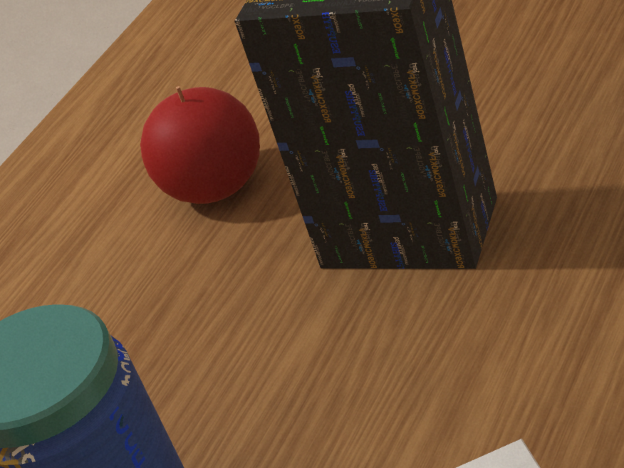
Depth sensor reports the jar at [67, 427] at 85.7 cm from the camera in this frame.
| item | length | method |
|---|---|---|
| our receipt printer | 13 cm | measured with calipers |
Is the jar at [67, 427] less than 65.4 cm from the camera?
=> no
